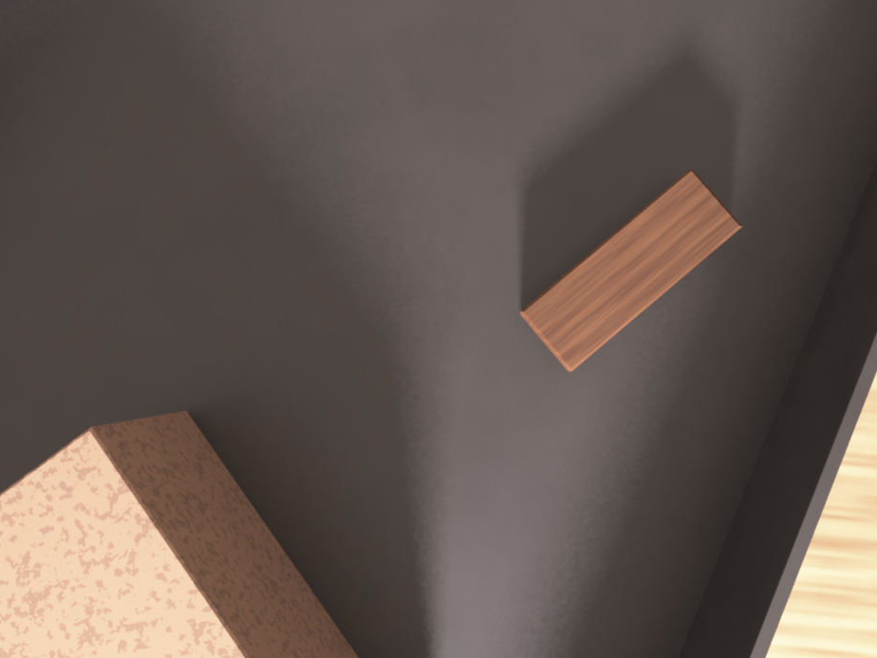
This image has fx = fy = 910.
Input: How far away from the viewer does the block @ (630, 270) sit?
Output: 34 centimeters
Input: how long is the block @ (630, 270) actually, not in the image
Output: 8.5 centimeters
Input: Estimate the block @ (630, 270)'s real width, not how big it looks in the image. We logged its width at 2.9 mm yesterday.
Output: That 2.9 mm doesn't fit this picture. I'd estimate 2.9 centimeters.
